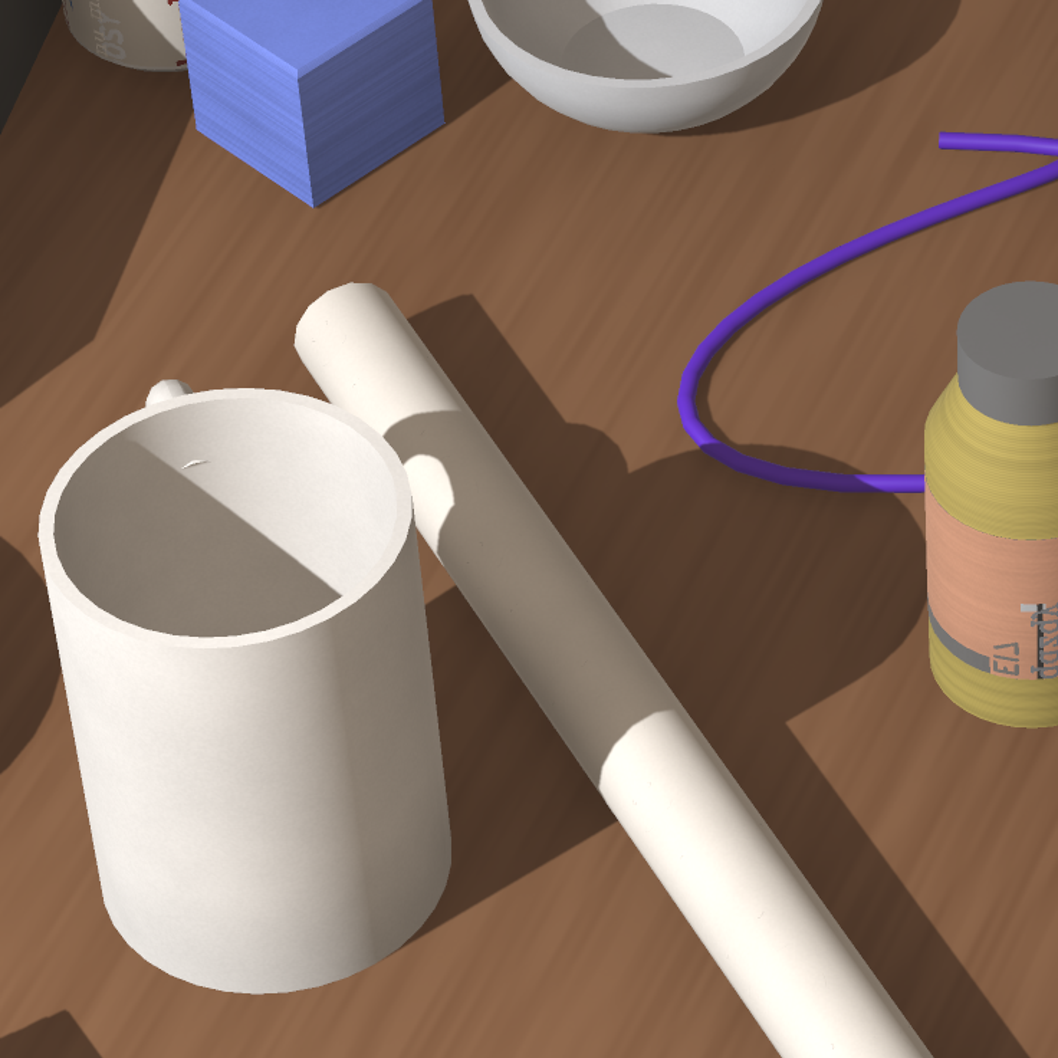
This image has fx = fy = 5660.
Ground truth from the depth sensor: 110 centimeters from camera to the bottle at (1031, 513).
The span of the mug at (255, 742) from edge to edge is 6.8 centimeters.
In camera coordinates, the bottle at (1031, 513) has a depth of 110 centimeters.
